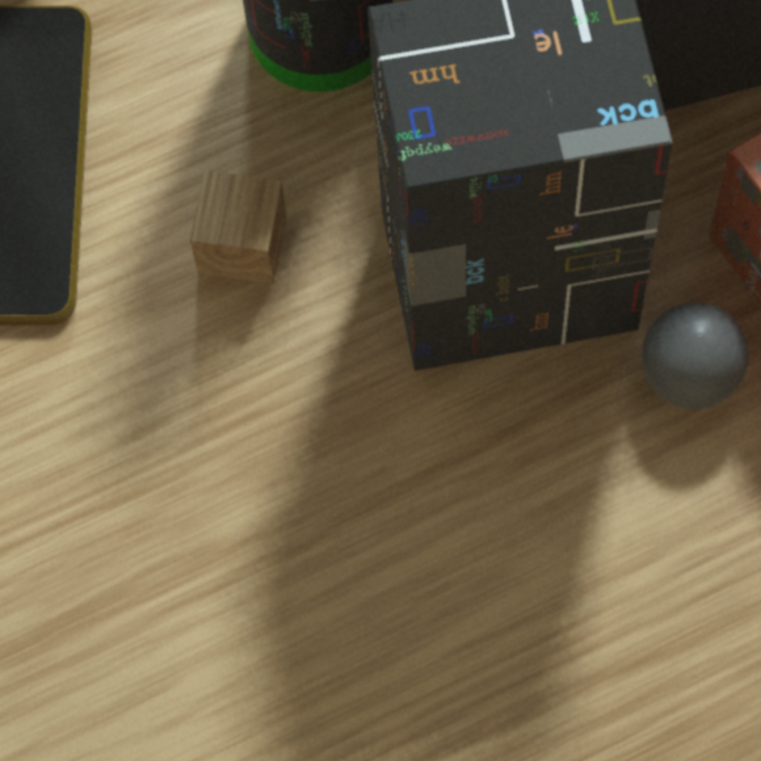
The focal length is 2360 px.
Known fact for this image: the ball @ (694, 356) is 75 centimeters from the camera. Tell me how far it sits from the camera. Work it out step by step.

Distance from the camera ≈ 75.0 cm (from the question)
There's nothing to calculate: the depth is 75.0 cm.
